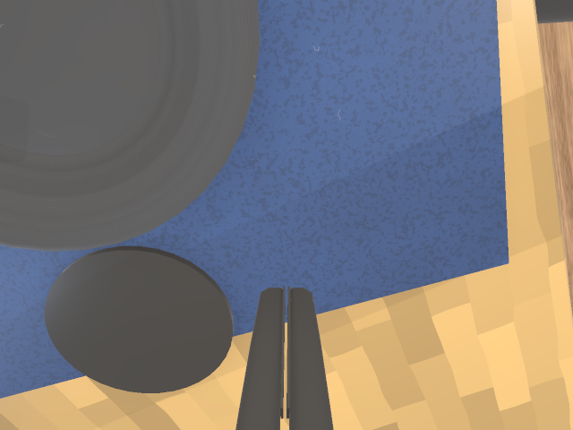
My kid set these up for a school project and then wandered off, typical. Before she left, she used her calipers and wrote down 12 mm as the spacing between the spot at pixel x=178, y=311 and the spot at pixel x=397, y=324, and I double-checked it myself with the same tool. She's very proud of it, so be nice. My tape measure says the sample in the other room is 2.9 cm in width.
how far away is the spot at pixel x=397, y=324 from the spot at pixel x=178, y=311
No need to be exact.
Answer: I think there's been a mix-up: it looks like 12 cm, not 12 mm.
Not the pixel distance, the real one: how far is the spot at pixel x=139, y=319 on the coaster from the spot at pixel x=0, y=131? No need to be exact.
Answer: They're about 10 cm apart.
